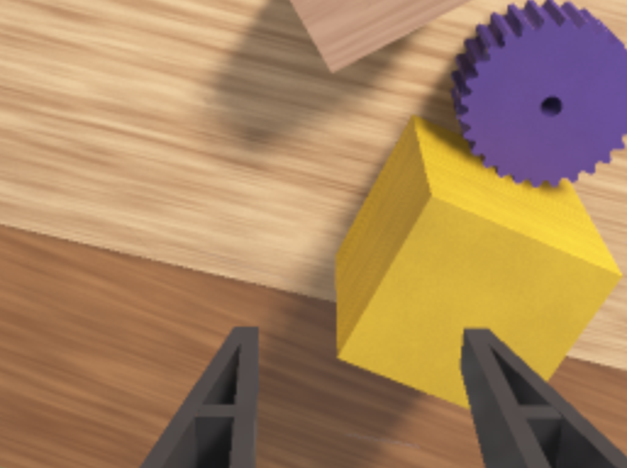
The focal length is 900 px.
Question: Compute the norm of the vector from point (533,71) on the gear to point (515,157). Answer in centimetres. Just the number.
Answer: 2.7

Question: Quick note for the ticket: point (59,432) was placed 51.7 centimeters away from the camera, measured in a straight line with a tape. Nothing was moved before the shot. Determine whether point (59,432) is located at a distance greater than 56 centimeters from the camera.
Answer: No.

